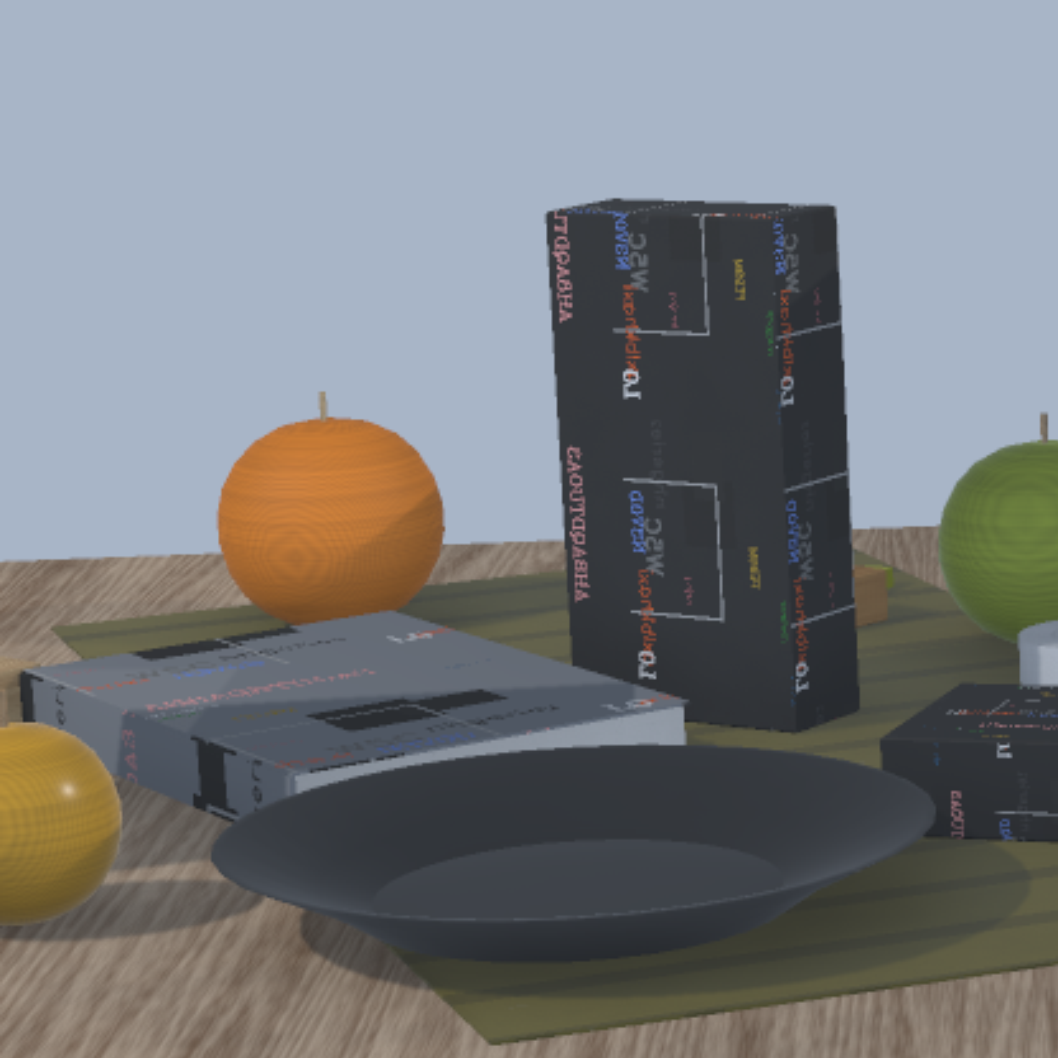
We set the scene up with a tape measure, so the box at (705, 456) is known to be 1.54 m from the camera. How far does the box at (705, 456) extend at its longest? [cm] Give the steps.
Depth ≈ 154.0 cm, as given
Endpoints: (690, 203), (715, 724)
Size in the image = √((715 − 690)² + (724 − 203)²) = 522 px
Focal length ≈ 4770 px
Real size = depth × size in the image ÷ focal length = 154.0 × 522 ÷ 4770 = 16.9 cm
